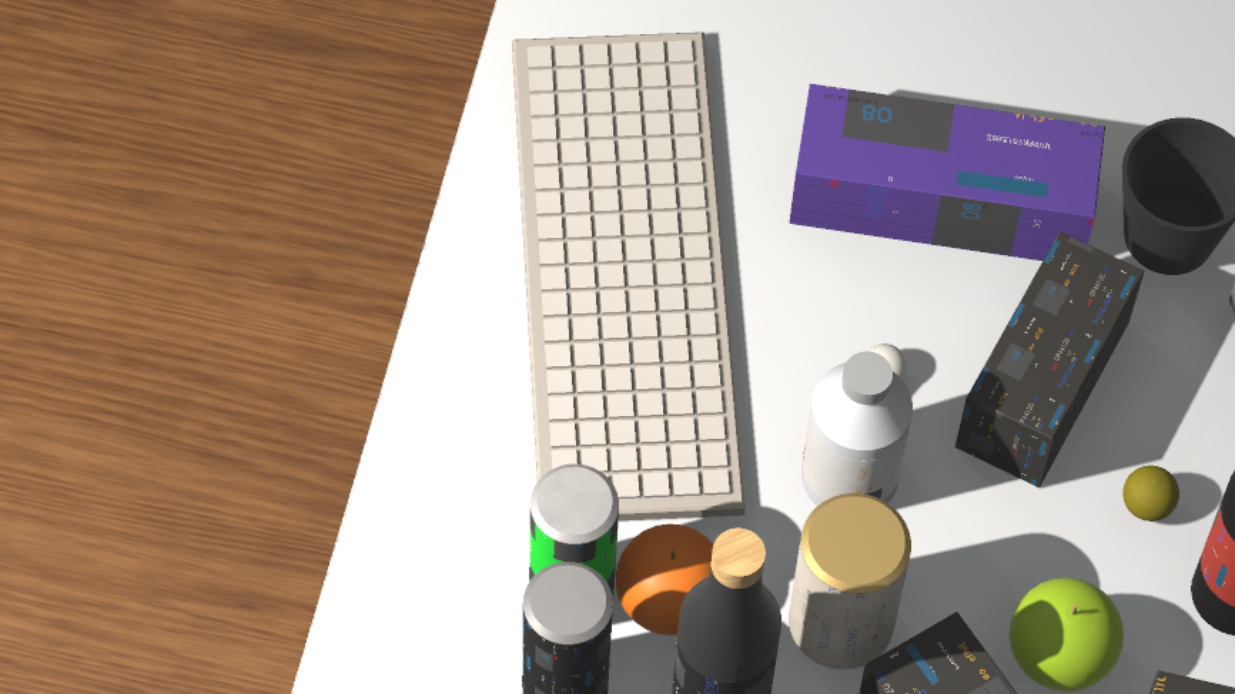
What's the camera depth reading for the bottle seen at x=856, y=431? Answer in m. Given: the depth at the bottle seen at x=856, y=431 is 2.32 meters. 2.32
